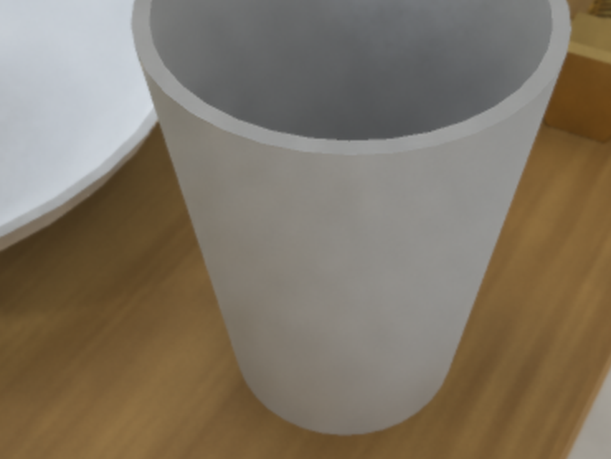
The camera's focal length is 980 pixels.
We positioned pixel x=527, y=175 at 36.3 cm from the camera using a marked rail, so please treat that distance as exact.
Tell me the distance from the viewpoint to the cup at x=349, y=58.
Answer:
Around 28.1 cm
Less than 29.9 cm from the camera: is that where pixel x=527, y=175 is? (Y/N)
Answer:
N
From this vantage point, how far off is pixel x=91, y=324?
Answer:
Around 32.1 cm
